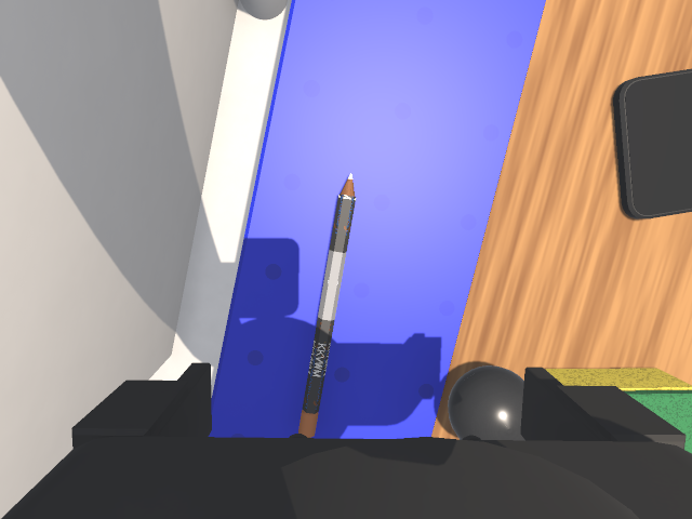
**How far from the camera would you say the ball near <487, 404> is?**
About 221 mm.

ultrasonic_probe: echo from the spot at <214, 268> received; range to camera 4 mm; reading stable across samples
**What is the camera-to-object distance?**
It looks closer to 966 mm, so I'd double-check that 4 mm.

